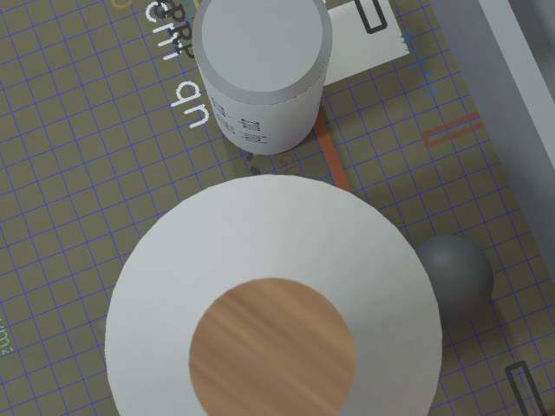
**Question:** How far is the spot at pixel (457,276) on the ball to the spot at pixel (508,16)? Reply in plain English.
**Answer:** The segment joining the spot at pixel (457,276) on the ball and the spot at pixel (508,16) has a length of 11.8cm.

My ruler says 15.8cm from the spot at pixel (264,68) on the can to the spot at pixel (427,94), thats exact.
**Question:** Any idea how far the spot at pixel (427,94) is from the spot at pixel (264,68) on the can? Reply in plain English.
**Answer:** Between the spot at pixel (264,68) on the can and the spot at pixel (427,94), the distance is 15.8cm.

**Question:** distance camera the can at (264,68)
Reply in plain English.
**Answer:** The distance from the camera to the can at (264,68) is 36.1cm.

